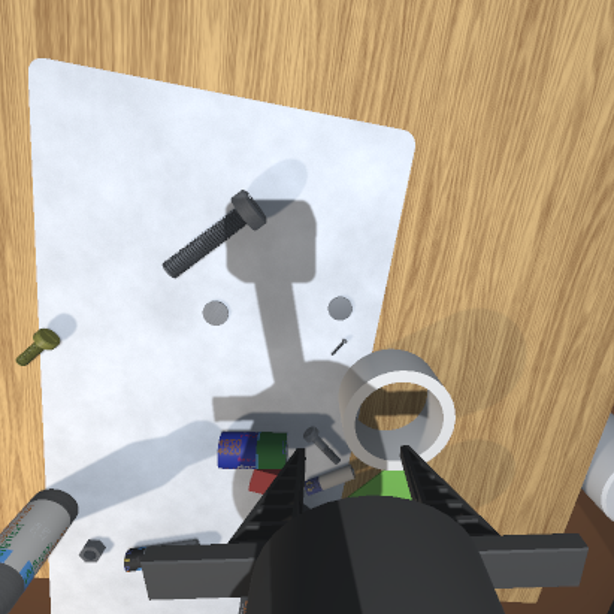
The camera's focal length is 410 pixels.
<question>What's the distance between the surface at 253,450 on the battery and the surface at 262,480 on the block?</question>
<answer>roughly 4.8 centimeters</answer>
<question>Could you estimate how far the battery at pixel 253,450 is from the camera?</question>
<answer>Maybe 36.3 centimeters.</answer>
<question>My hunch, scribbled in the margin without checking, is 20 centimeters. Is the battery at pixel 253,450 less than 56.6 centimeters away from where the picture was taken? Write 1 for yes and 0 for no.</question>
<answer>1</answer>
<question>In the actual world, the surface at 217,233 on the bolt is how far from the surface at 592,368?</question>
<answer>That's roughly 36.9 centimeters.</answer>
